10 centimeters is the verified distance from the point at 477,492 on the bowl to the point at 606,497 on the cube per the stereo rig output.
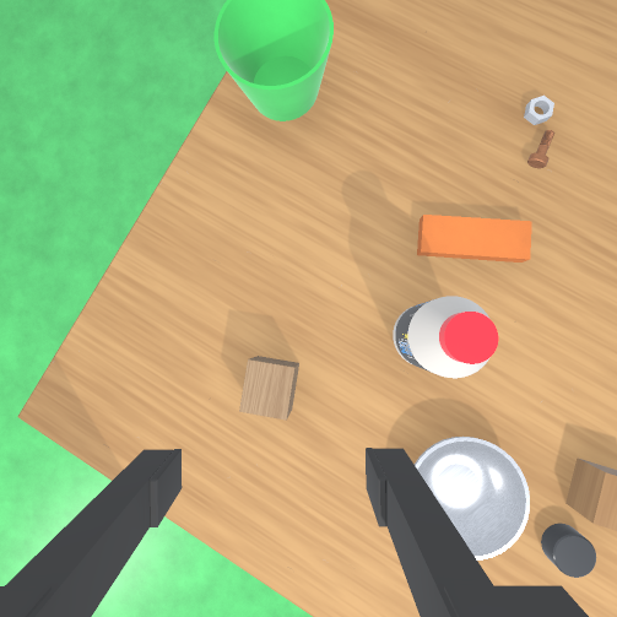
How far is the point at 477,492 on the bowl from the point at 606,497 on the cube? 10 centimeters
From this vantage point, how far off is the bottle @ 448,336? About 28.7 centimeters
